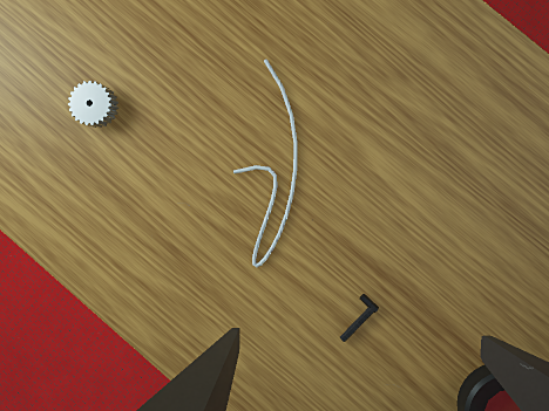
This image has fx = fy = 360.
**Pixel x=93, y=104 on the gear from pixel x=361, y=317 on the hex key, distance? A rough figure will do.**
36 cm

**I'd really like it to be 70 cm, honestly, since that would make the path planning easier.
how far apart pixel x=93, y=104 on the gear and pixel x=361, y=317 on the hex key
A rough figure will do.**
36 cm

